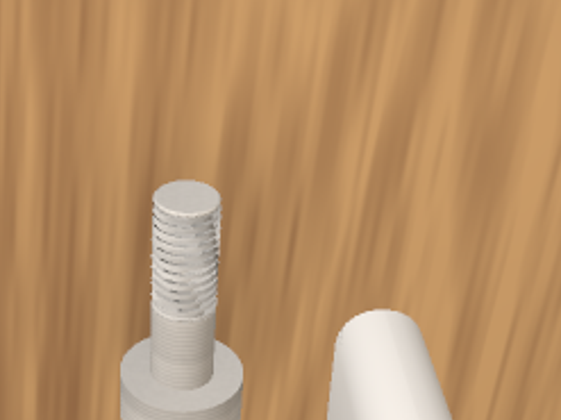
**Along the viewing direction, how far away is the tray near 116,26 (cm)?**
It's about 13.4 cm away.

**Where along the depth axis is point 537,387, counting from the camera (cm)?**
16.6 cm, roughly.

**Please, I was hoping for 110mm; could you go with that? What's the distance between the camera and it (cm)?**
It's about 16.6 cm away.

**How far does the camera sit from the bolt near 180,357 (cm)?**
I'd estimate 14.4 cm.

